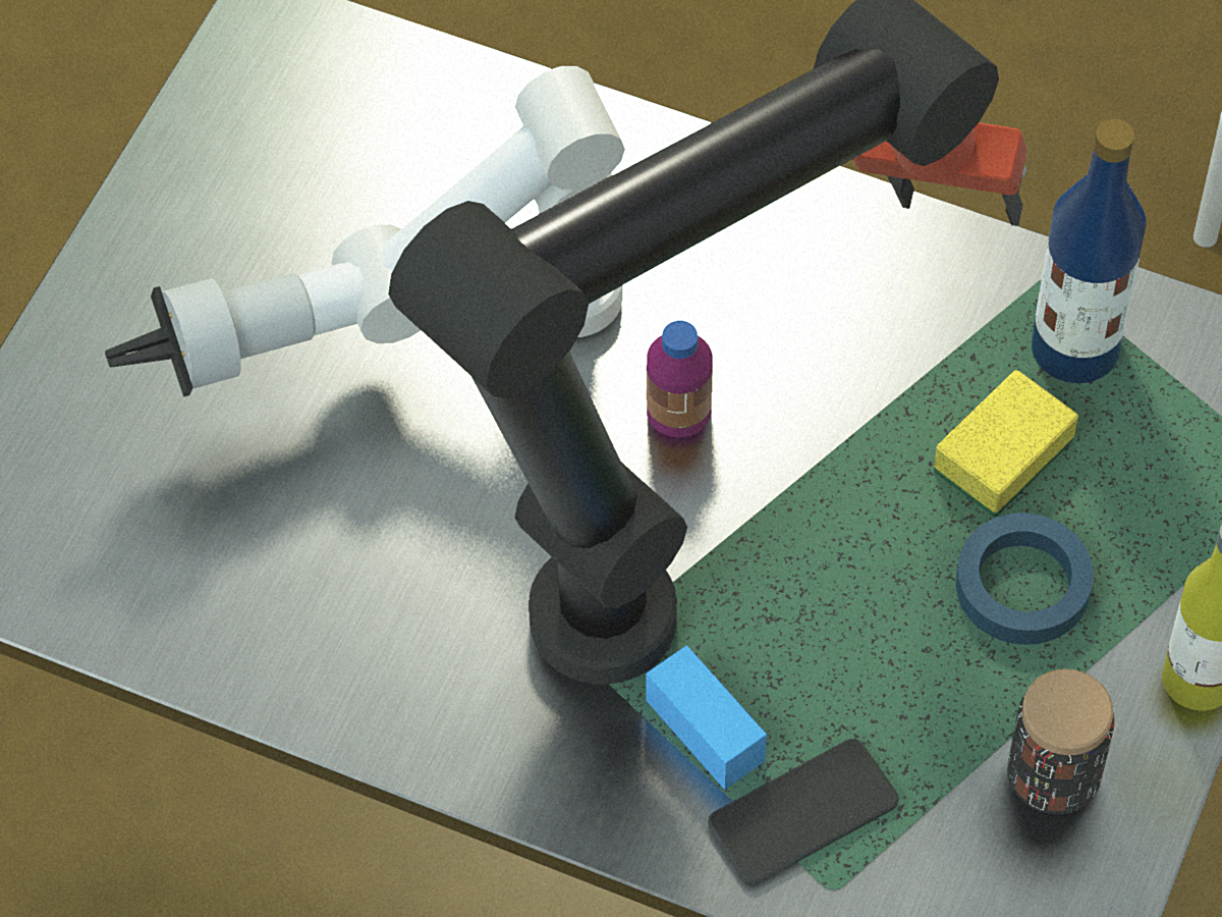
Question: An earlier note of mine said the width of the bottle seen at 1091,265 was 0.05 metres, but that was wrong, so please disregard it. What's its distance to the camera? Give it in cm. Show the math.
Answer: Real size ~ 7.5 cm
Edges: (1048, 241), (1139, 260)
Size in the image = sqrt((1139 - 1048)**2 + (260 - 241)**2) = 93 px
Focal length ~ 3520 px
Depth = focal length * real size / size in the image = 3520 * 7.5 / 93 = 283.9 cm
